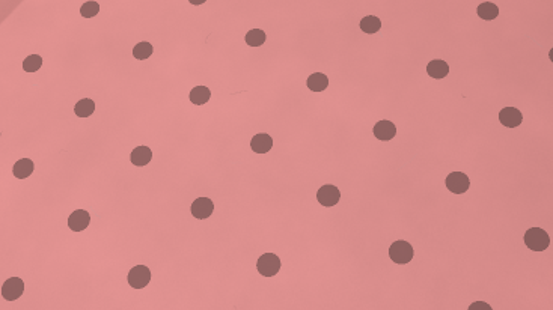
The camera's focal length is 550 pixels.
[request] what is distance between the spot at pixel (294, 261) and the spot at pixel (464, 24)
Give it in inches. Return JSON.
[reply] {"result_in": 5.4}
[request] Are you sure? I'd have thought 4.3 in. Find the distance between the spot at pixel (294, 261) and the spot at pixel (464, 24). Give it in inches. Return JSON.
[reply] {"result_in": 5.4}
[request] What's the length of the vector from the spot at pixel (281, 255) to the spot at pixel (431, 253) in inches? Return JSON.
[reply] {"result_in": 2.5}
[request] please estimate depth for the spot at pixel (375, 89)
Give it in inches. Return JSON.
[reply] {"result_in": 9.9}
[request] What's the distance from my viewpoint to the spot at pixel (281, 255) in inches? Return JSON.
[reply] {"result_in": 9}
